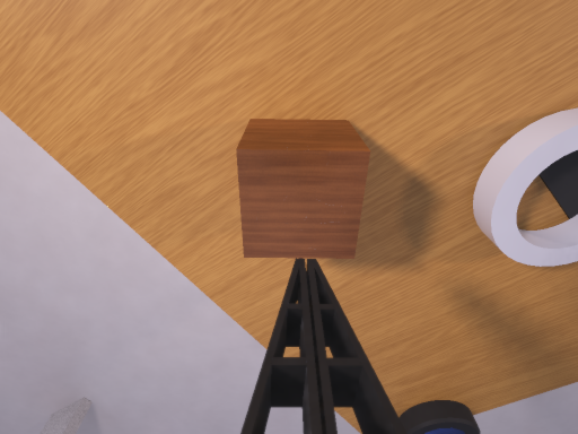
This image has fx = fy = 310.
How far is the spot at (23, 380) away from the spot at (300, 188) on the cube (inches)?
That's roughly 74in.
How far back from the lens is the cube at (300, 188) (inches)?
Around 6.2in.
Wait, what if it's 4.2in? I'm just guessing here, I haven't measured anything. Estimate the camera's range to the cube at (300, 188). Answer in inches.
About 6.2in from the camera.
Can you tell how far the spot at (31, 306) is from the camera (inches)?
Roughly 46.3in.
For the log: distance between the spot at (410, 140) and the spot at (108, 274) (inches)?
The distance is about 45.9in.
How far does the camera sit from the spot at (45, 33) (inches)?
Its depth is about 7.1in.
